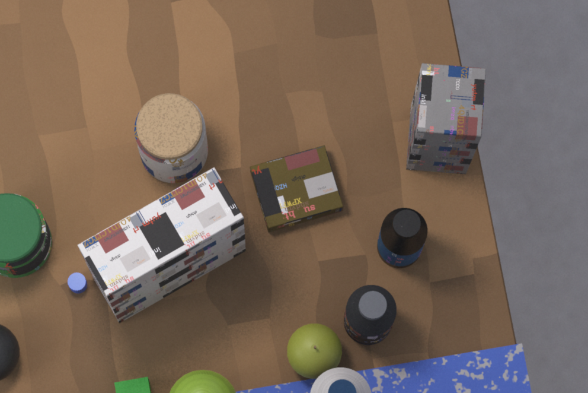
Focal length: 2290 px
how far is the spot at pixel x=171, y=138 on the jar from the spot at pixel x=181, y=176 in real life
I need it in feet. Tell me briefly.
approx 0.3 ft
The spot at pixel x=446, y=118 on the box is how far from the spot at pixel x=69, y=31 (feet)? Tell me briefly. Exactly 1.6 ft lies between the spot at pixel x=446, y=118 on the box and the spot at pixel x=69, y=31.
It comes to 1.6 ft.
